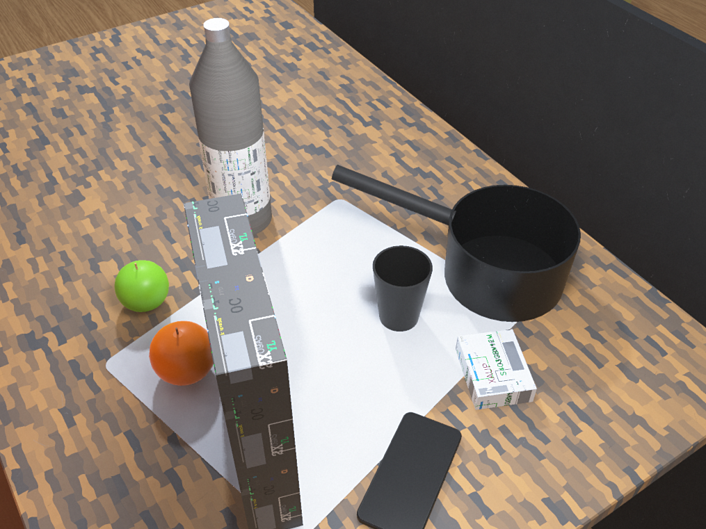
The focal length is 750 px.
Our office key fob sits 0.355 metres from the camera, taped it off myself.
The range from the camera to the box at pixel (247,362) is 0.583 metres.
